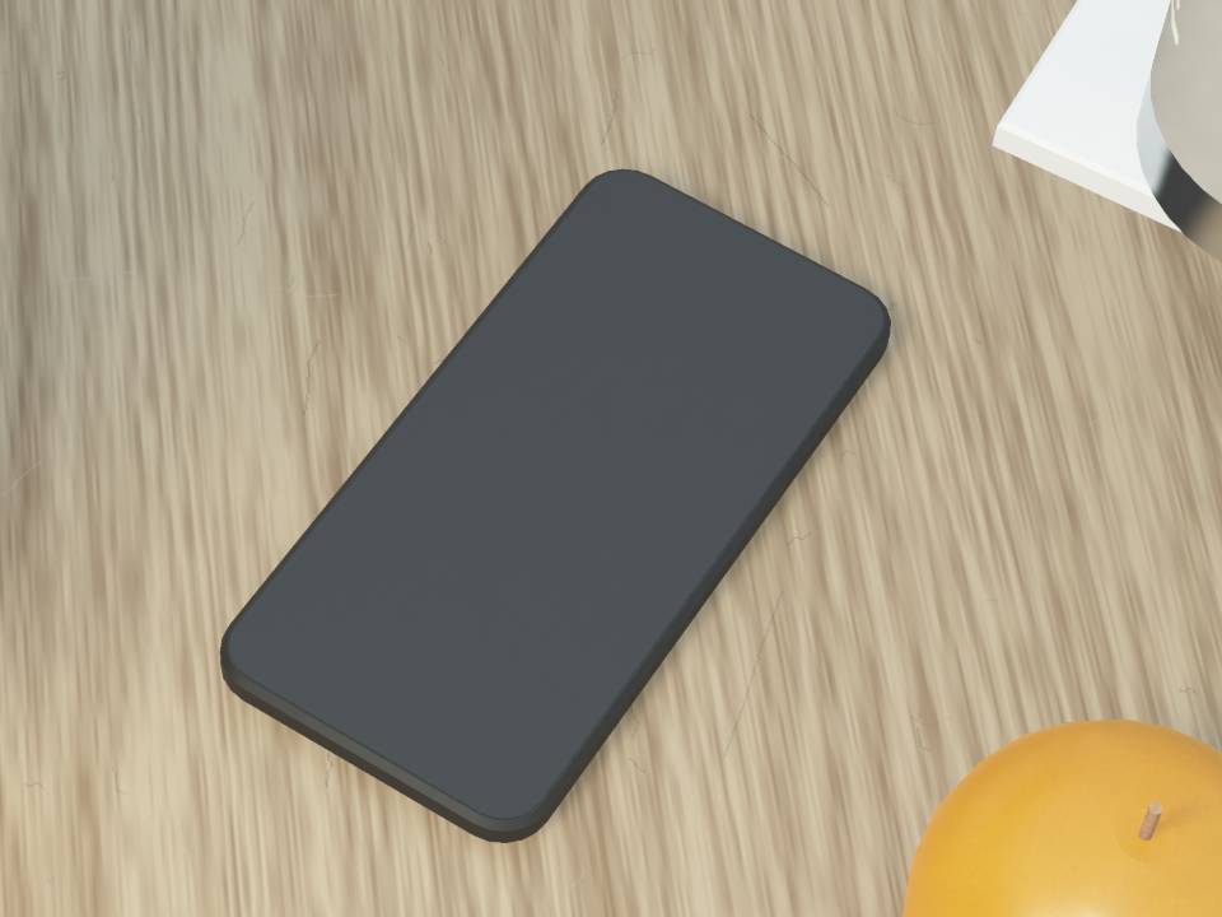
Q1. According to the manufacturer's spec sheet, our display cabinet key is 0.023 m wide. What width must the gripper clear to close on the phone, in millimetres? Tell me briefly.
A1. Just about 78 millimetres.

